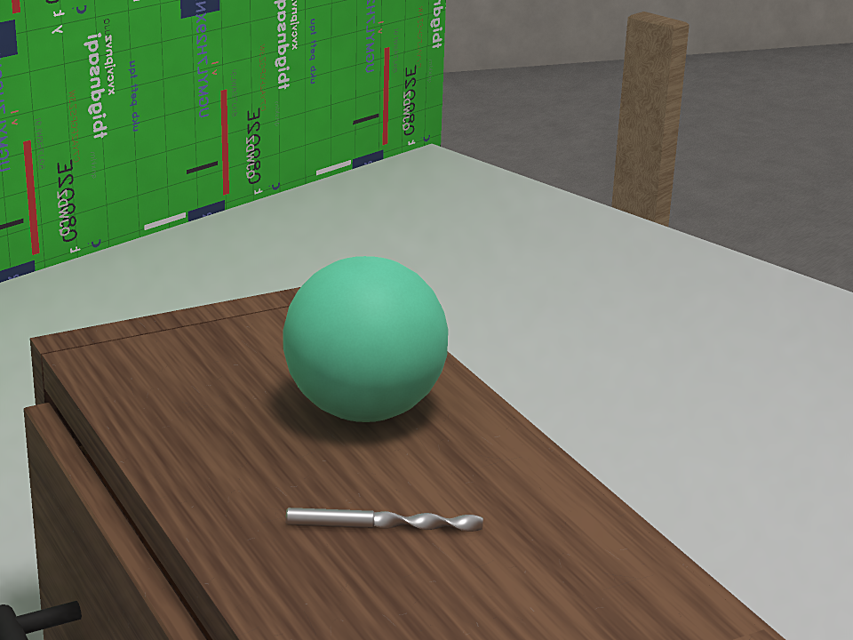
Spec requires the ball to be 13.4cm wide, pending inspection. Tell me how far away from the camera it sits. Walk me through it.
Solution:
Actual span ≈ 6.5 cm
Edges: (307, 397), (423, 281)
Span in the image = √((423 − 307)² + (397 − 281)²) = 164 px
Focal length ≈ 1630 px
Distance = focal length × actual span ÷ span in the image = 1630 × 6.5 ÷ 164 = 64.6 cm
